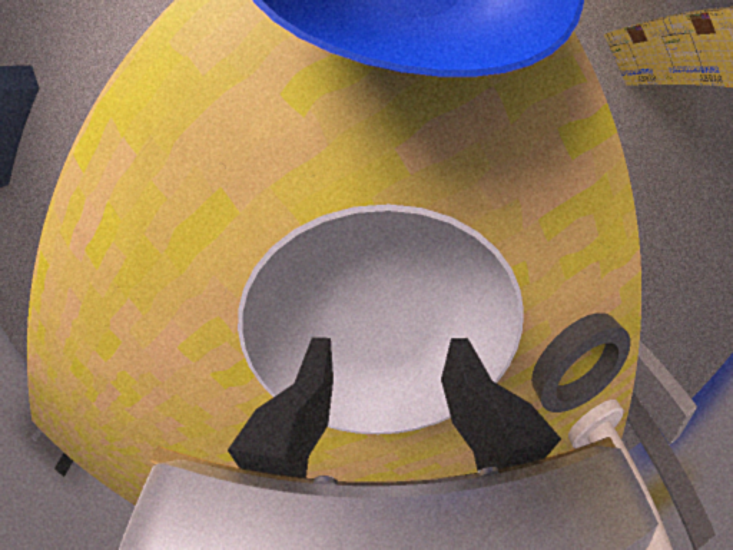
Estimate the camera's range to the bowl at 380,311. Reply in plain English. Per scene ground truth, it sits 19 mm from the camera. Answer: That 19 mm doesn't fit this picture. I'd estimate 19.2 centimetres.
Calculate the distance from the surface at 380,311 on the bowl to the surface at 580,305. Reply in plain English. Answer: Close to 17.2 centimetres.
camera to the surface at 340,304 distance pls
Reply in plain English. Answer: I'd estimate 19 centimetres.
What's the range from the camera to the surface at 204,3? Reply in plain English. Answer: About 10.2 centimetres from the camera.
